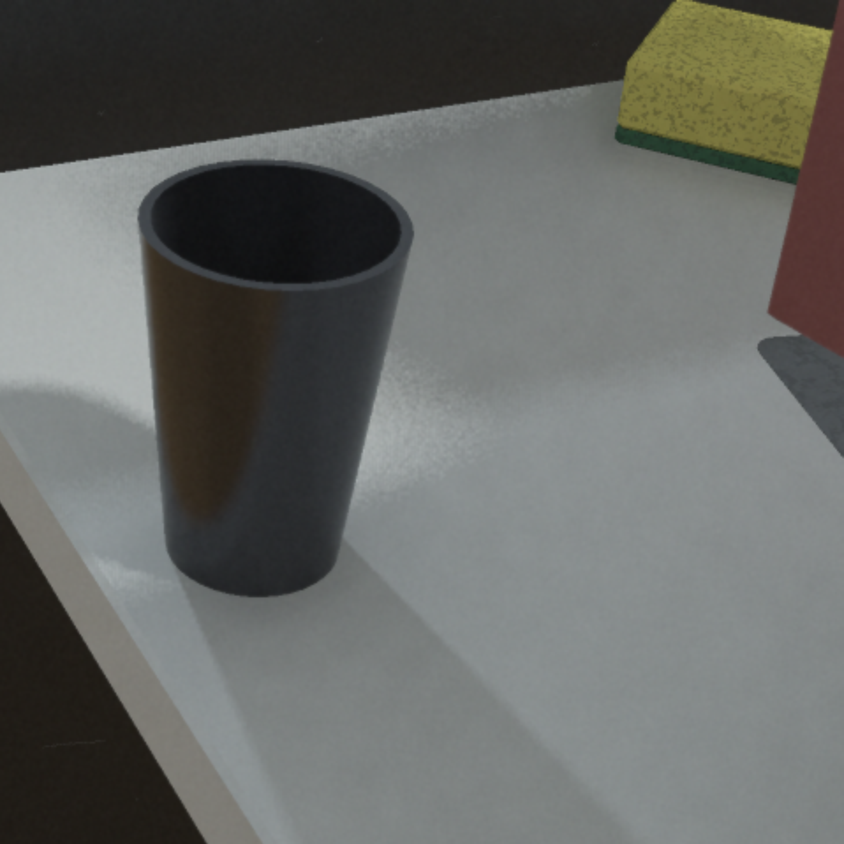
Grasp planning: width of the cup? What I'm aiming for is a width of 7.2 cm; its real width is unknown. about 5.6 cm
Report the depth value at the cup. about 46.5 cm
